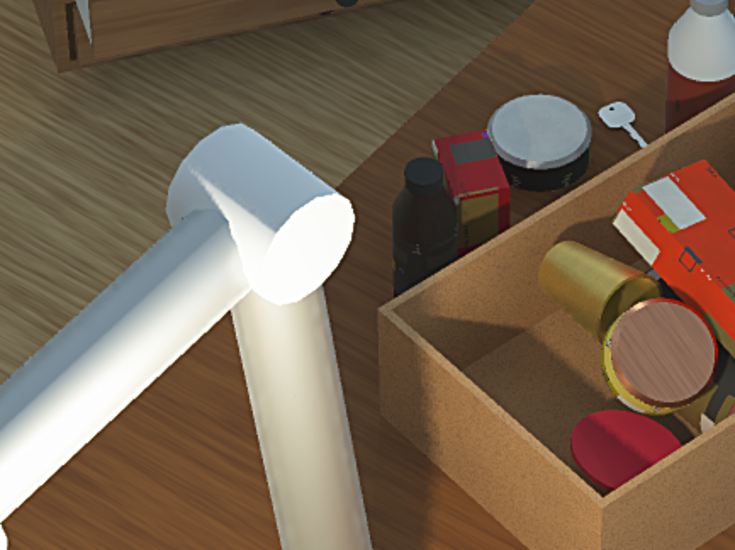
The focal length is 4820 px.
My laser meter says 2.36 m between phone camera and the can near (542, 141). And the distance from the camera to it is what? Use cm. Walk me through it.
Depth = 236.0 cm (given)
So the depth is 236.0 cm.
